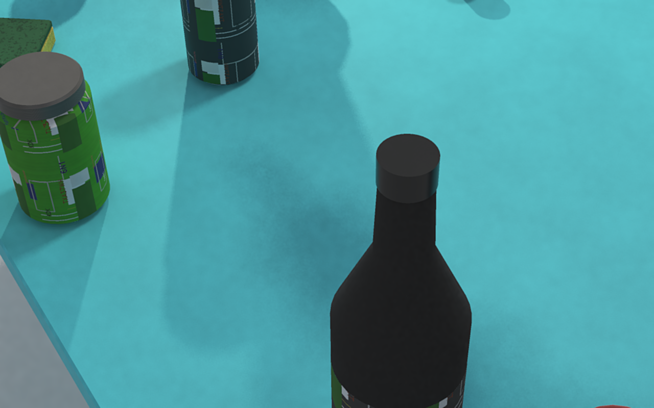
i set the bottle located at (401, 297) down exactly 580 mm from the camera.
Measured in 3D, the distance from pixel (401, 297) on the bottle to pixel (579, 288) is 336 mm.
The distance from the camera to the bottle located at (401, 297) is 580 mm.
